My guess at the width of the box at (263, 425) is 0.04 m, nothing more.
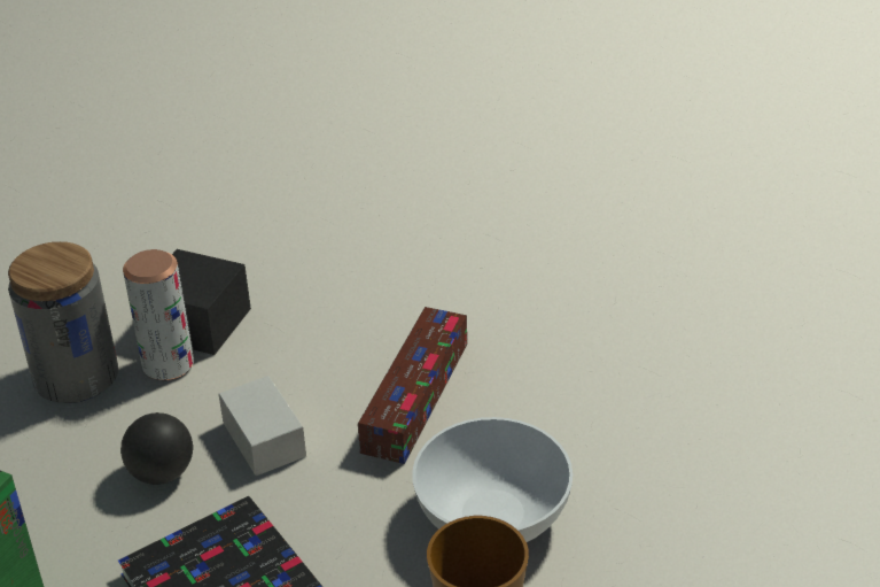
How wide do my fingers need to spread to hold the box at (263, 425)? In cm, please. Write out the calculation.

Depth ≈ 138.8 cm
Endpoints: (235, 441), (289, 408)
Span in pixels = √((289 - 235)² + (441 - 408)²) = 63 px
Focal length ≈ 1460 px
True span = depth × span in pixels / focal length = 138.8 × 63 / 1460 = 6.0 cm
